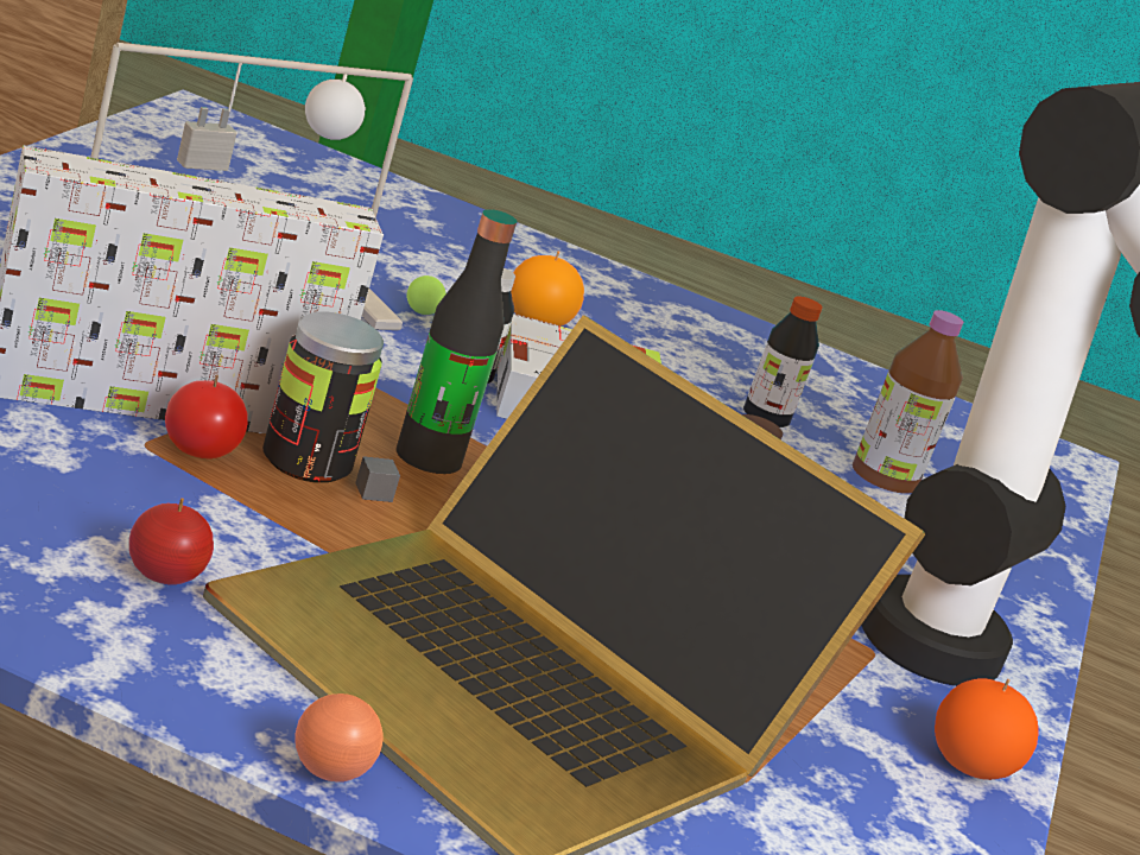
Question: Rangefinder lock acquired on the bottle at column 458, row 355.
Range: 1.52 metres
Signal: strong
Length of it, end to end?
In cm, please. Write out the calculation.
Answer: Depth = 152.0 cm (as stated)
Endpoints: (424, 470), (501, 211)
Size in pixels = sqrt((501 - 424)^2 + (470 - 211)^2) = 270 px
Focal length: about 2040 px
Actual size = depth * size in pixels / focal length = 152.0 * 270 / 2040 = 20.1 cm
